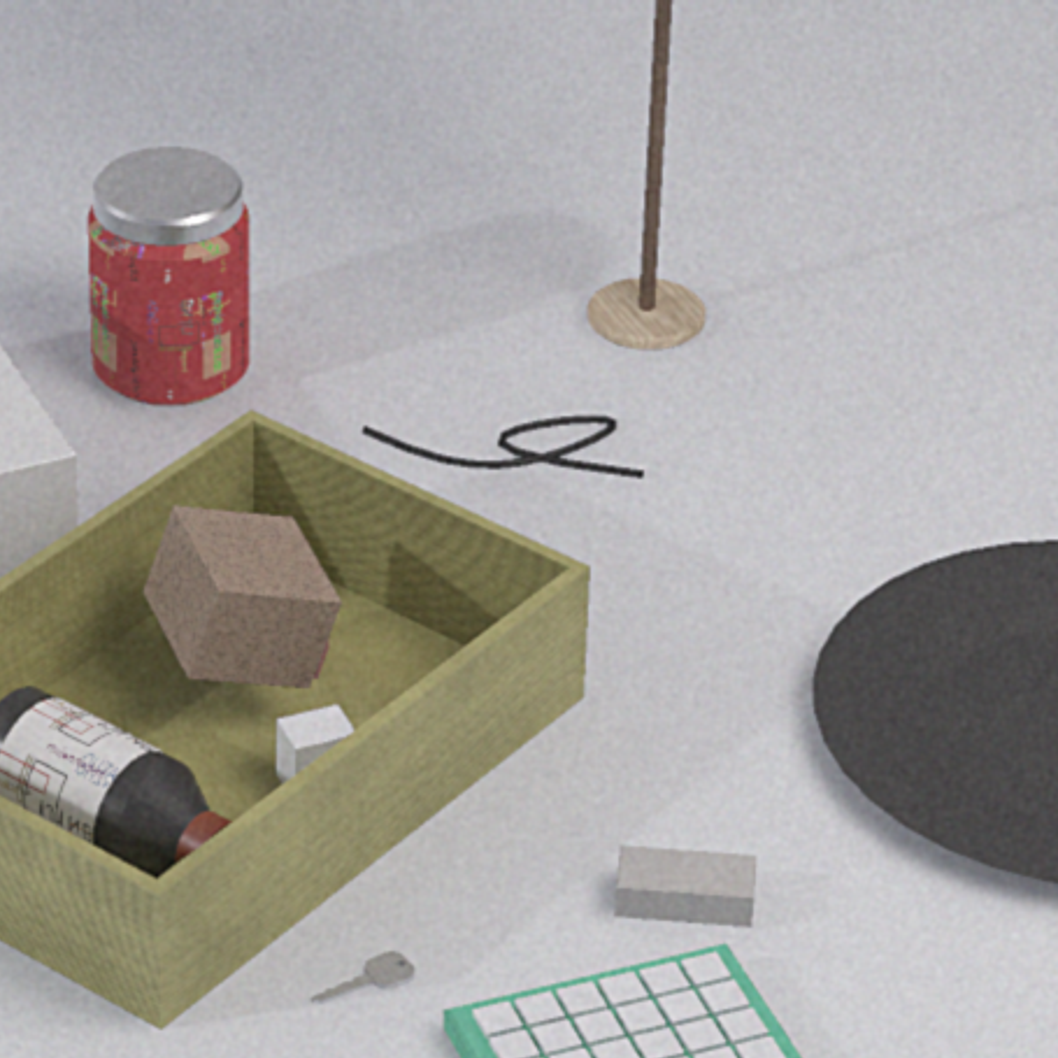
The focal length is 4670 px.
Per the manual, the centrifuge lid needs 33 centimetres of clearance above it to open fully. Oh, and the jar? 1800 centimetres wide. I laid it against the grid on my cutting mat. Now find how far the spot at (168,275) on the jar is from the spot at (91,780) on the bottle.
About 37 centimetres.

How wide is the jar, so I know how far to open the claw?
Roughly 8 centimetres. The 1800 centimetres figure must have the wrong number or unit.

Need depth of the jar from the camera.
230 centimetres or so.

